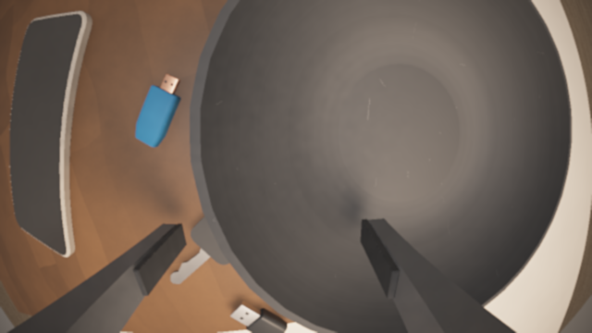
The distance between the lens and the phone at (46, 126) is 0.09m.
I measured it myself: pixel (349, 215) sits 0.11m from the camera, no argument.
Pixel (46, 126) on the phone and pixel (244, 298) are 0.16m apart.
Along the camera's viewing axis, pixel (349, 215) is 0.11m out.
